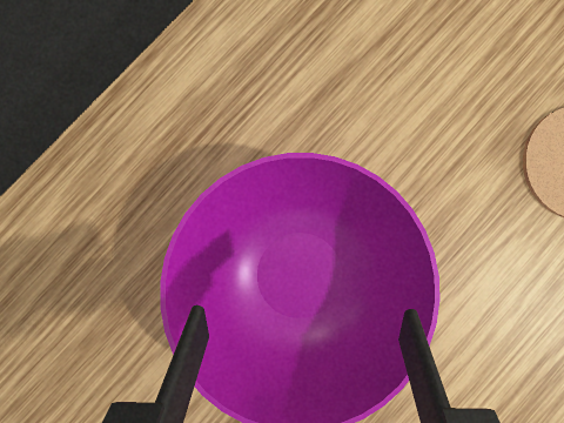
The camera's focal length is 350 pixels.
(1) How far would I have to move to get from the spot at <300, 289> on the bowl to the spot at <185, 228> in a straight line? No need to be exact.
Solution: 10 cm
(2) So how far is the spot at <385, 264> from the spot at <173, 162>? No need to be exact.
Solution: 18 cm
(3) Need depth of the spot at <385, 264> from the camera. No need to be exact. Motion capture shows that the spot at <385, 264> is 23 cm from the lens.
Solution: 23 cm
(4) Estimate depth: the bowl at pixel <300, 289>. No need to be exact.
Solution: 25 cm
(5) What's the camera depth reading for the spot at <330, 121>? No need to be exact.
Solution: 26 cm
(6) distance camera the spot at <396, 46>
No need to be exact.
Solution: 26 cm
